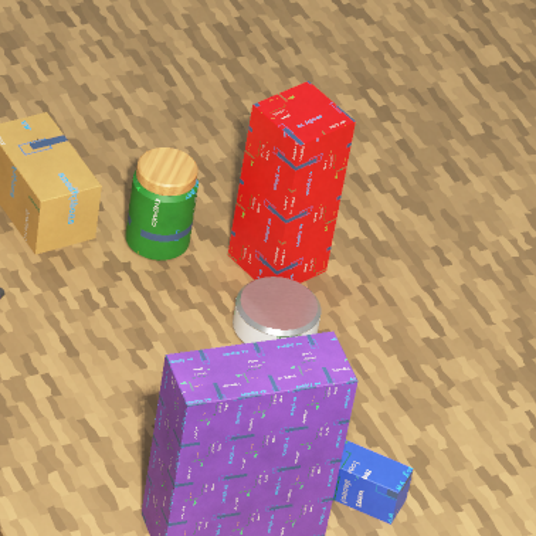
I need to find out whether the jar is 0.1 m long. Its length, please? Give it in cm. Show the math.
Depth ≈ 301.9 cm
Opposite edges: (154, 258), (170, 147)
Span in the image = √((170 - 154)² + (258 - 147)²) = 112 px
Focal length ≈ 3010 px
True span = depth · span in the image / focal length = 301.9 · 112 / 3010 = 11.2 cm
